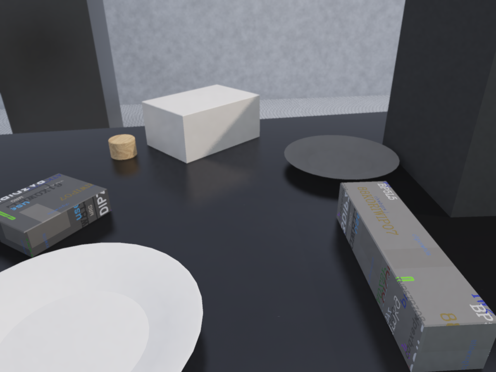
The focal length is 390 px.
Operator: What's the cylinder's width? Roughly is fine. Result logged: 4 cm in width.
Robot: 4 cm
